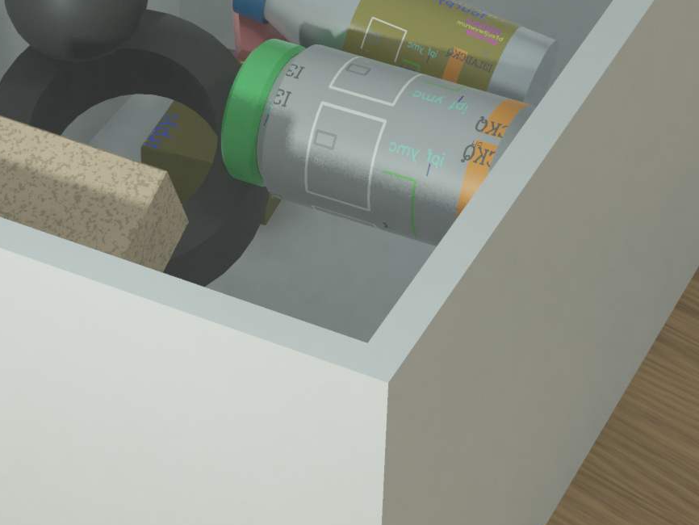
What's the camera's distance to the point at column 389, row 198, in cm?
approx. 98 cm
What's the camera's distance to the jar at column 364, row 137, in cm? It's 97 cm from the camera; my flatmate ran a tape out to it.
97 cm
